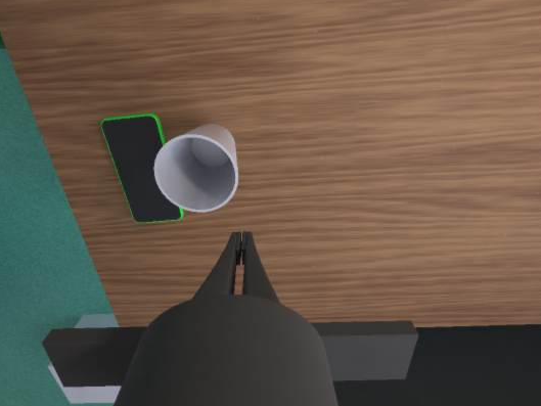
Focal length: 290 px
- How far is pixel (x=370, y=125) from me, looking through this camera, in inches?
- Roughly 14.5 inches.
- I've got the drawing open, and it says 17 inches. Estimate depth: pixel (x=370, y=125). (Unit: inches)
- 17 inches.
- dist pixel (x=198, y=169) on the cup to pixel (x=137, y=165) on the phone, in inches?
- Roughly 4 inches.
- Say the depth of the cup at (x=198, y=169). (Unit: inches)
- Roughly 17.1 inches.
